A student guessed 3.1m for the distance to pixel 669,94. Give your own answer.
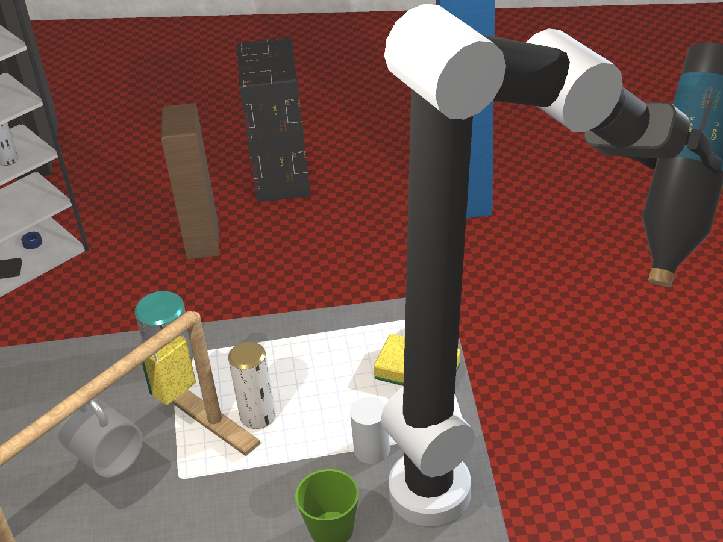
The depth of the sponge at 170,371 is 1.62m.
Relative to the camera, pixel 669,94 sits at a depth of 3.72m.
